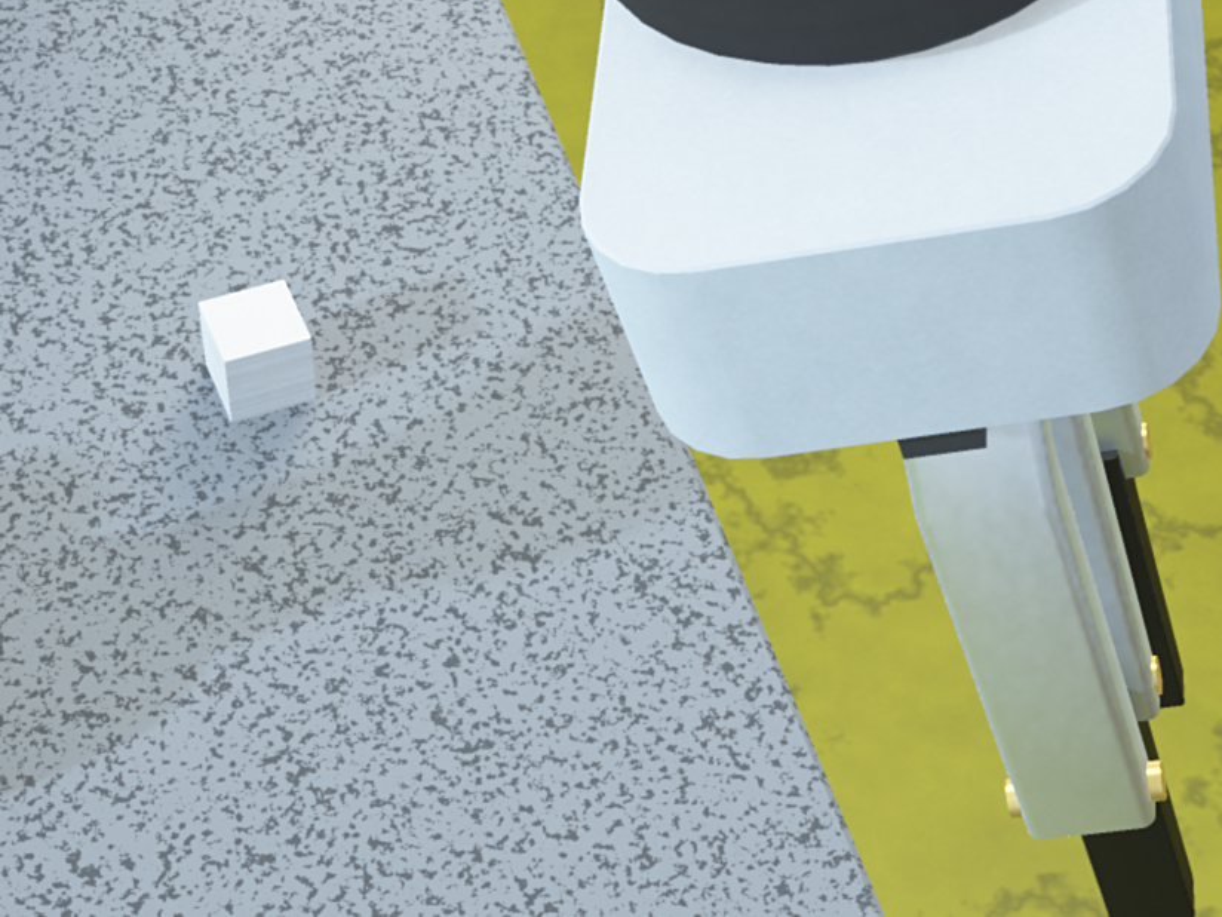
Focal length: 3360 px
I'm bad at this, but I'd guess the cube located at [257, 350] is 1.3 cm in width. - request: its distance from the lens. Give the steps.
Physical span ~ 2.9 cm
Edge pixels: (206, 365), (309, 337)
Span in pixels = sqrt((309 - 206)**2 + (365 - 337)**2) = 107 px
Depth = focal length * physical span / span in pixels = 3360 * 2.9 / 107 = 91.1 cm
